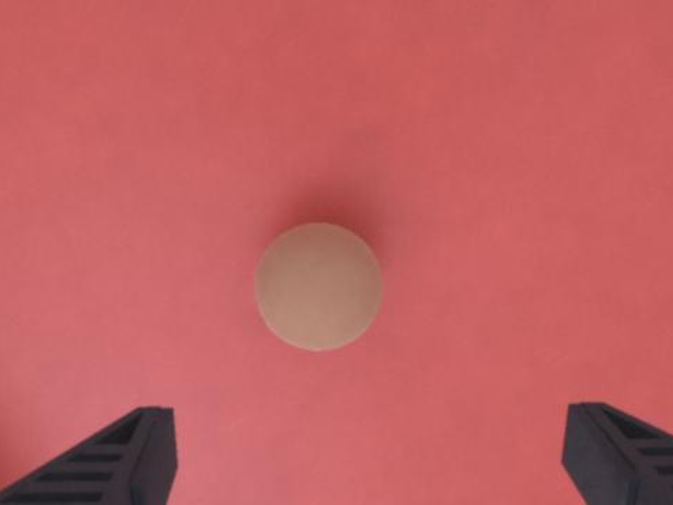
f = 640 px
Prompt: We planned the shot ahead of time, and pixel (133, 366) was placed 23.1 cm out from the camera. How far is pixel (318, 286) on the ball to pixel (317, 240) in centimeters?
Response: About 1.4 cm.

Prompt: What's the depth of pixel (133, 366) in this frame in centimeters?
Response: 23.1 cm.

